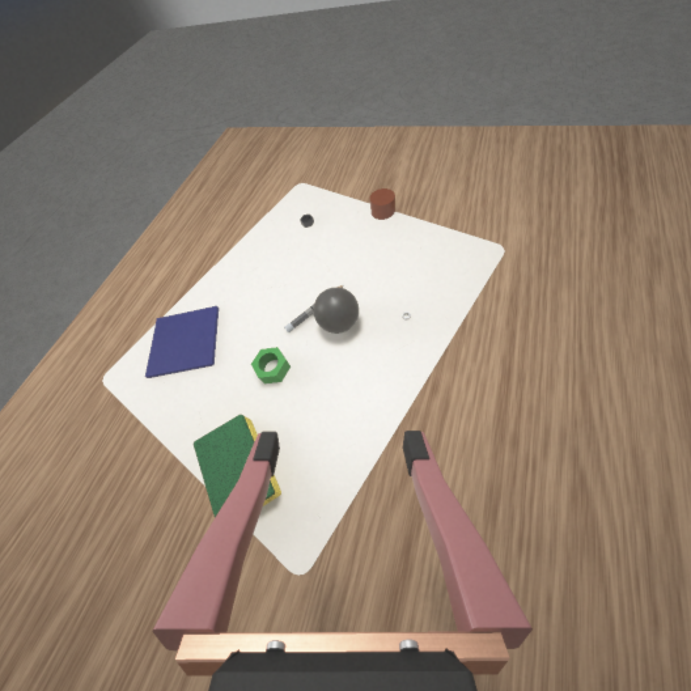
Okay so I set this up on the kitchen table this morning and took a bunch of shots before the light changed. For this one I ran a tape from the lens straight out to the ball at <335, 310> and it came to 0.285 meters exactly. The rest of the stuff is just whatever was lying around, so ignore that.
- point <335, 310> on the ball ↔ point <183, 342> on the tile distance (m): 0.189
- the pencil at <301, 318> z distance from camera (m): 0.331
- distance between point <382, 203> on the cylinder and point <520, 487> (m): 0.333
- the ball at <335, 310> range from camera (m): 0.285
